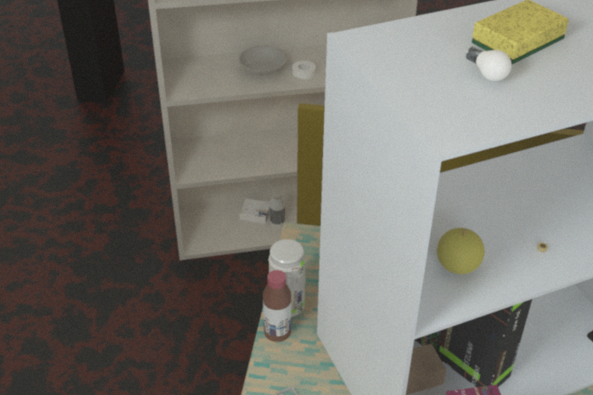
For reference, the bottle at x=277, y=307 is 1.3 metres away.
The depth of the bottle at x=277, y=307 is 1.3 metres.
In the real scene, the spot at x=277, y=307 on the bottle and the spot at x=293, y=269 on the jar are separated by 0.07 metres, point to point.
